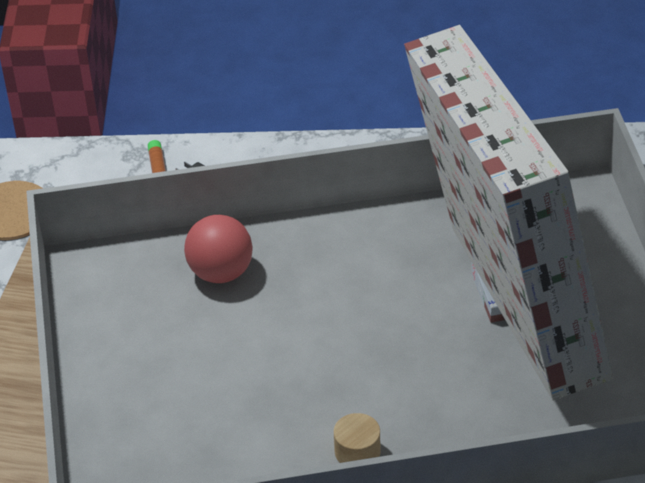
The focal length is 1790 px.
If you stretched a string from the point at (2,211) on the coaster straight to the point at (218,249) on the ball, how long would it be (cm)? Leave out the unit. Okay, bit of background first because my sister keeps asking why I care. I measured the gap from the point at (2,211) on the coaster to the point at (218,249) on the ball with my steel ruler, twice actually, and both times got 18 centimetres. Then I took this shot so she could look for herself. 18
